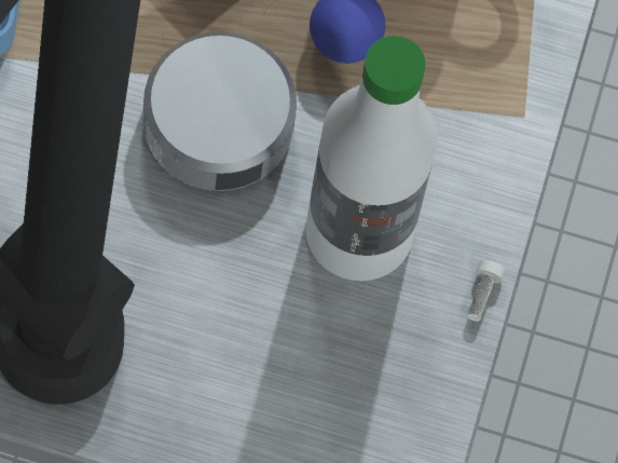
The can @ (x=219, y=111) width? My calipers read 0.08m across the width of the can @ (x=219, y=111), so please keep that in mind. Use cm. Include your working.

Real size = 8.0 cm (as stated)
Answer: 8.0 cm
